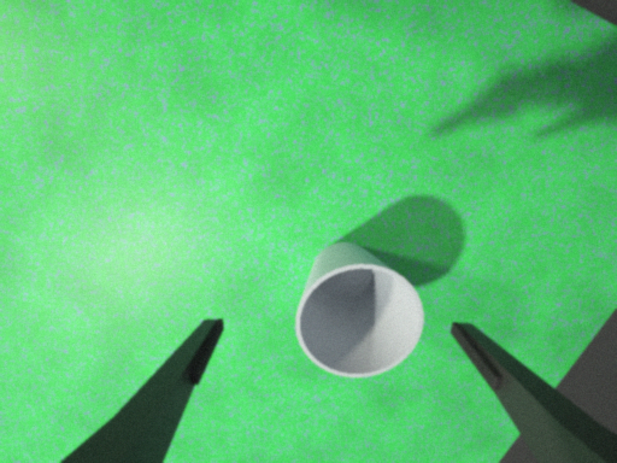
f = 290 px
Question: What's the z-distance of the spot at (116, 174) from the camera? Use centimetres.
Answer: 26.4 centimetres

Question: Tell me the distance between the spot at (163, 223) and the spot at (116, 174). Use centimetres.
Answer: 6 centimetres

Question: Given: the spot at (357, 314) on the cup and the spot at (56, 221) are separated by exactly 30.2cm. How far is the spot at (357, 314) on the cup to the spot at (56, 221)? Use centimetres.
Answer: 30.2 centimetres

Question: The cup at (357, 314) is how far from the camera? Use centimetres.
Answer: 27.1 centimetres

